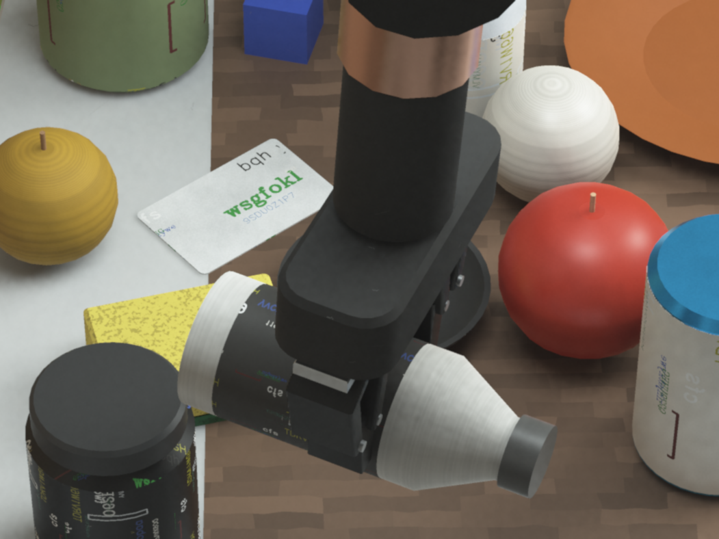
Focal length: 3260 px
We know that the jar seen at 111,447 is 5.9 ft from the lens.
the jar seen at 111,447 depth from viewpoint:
5.9 ft
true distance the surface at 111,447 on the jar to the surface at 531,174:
1.3 ft
